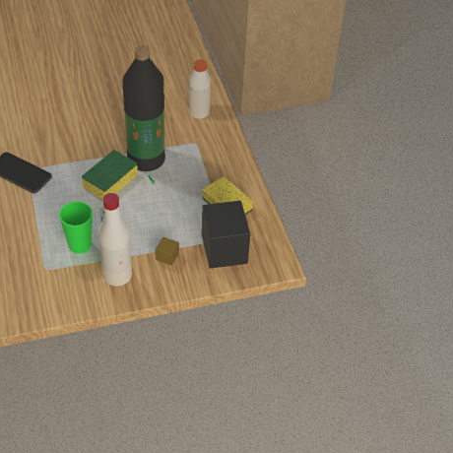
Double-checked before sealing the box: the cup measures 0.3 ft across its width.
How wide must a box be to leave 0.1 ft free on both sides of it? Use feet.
0.5 ft
